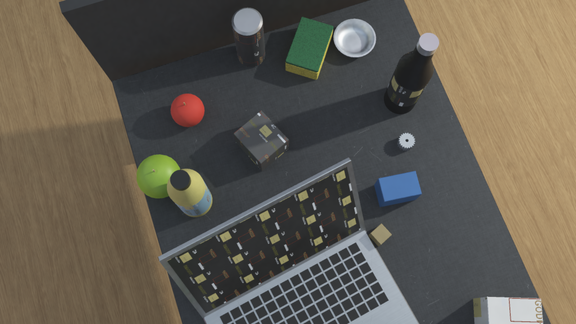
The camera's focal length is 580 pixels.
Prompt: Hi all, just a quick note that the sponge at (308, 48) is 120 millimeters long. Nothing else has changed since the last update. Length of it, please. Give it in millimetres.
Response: 120 millimeters.

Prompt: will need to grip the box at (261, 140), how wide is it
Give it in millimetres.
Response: 95 millimeters.

